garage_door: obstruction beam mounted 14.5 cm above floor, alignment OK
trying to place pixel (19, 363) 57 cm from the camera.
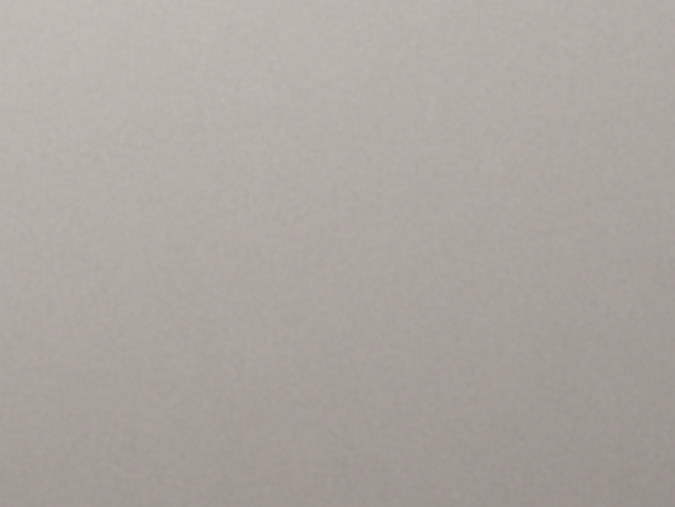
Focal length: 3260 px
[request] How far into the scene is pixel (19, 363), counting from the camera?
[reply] 45.5 cm
